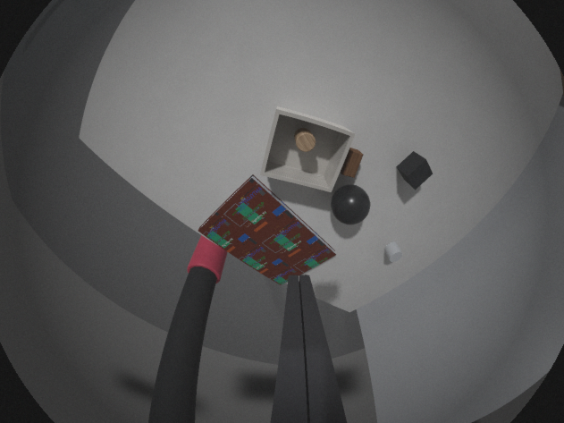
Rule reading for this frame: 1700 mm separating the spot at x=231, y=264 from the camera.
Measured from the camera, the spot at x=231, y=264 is 1700 mm away.
